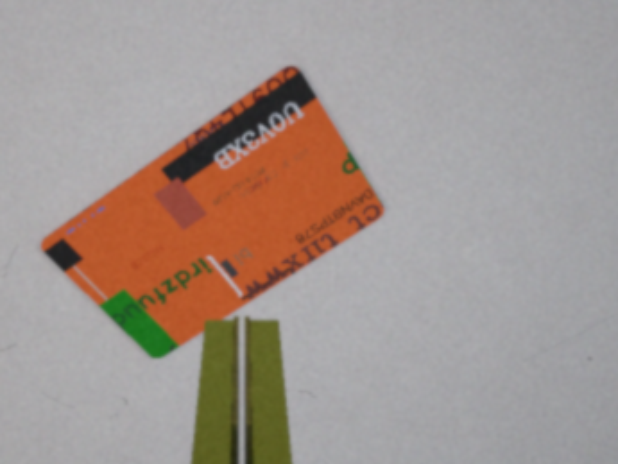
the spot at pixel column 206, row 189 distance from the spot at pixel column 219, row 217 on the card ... 1 cm.
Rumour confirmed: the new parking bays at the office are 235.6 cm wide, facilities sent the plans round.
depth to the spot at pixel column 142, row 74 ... 14.2 cm.
